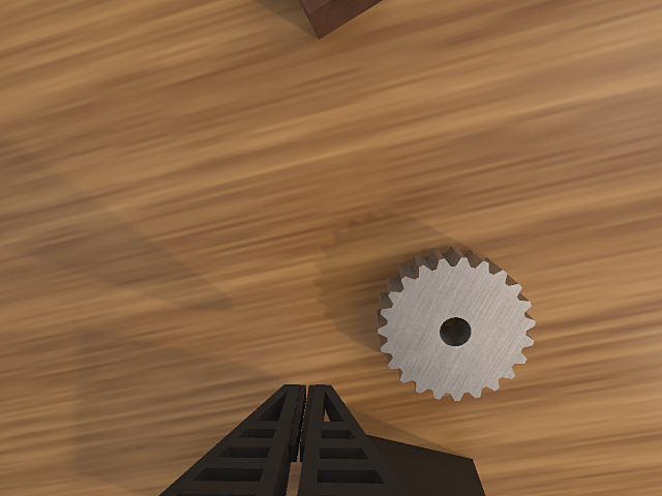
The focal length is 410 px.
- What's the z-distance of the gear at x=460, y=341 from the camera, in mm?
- The gear at x=460, y=341 sits 124mm from the camera.
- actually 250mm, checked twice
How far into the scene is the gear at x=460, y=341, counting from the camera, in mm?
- Relative to the camera, the gear at x=460, y=341 sits at a depth of 250mm.
